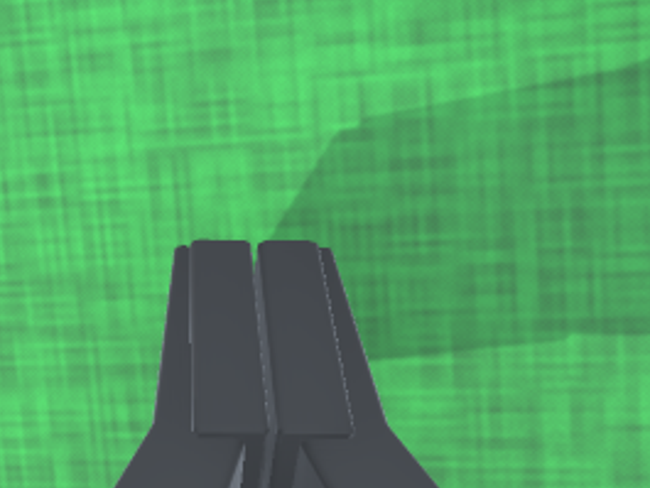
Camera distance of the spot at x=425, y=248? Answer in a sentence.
The range from the camera to the spot at x=425, y=248 is 4.5 inches.
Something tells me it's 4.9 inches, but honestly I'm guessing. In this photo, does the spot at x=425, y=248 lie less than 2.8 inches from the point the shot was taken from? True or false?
False
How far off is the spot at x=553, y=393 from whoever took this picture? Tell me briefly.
The depth at the spot at x=553, y=393 is 4.7 inches.
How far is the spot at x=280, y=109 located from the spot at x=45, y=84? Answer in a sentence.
The distance from the spot at x=280, y=109 to the spot at x=45, y=84 is 1.3 inches.
